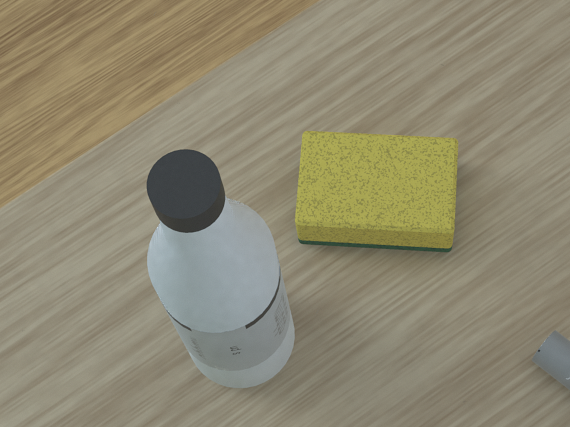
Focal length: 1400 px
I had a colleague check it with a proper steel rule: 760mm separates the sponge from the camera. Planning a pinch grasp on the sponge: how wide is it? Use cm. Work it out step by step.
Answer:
Distance = 76.0 cm (given)
Edge pixels: (298, 187), (455, 195)
Span in pixels = sqrt((455 - 298)**2 + (195 - 187)**2) = 157 px
Real span = distance * span in pixels / focal length = 76.0 * 157 / 1400 = 8.5 cm
